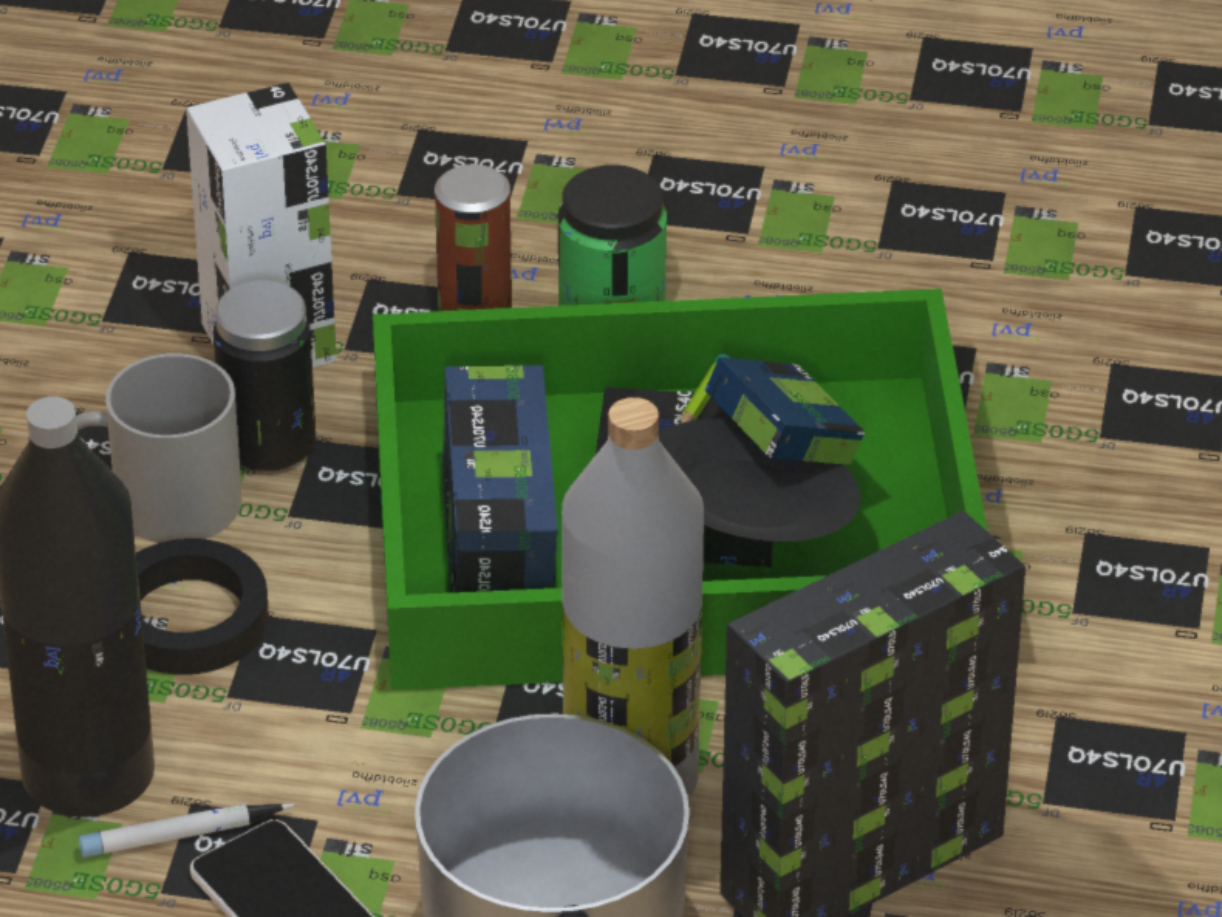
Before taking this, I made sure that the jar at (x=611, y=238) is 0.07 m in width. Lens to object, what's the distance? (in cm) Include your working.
True size ≈ 7.0 cm (your figure)
Edges: (559, 235), (665, 235)
Apparent size = 665 − 559 = 106 px
Focal length ≈ 4730 px
Distance = focal length × true size ÷ apparent size = 4730 × 7.0 ÷ 106 = 312.4 cm
